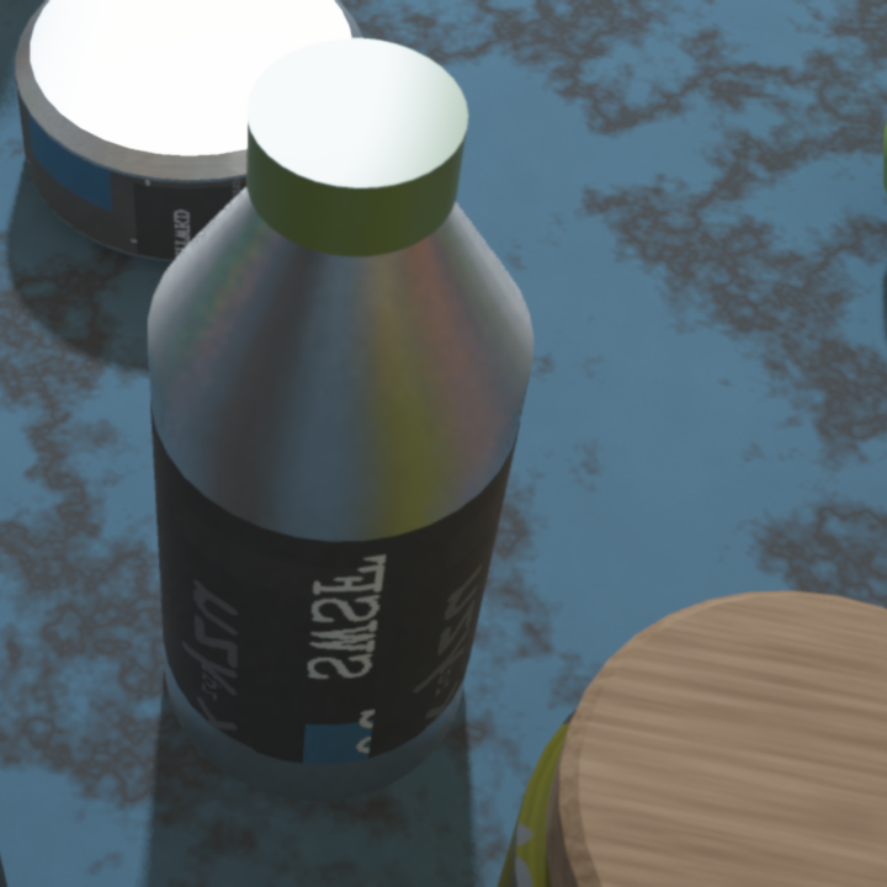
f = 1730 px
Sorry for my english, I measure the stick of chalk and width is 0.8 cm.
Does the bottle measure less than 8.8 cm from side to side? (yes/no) yes
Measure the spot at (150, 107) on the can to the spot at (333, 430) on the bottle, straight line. 17.4 cm
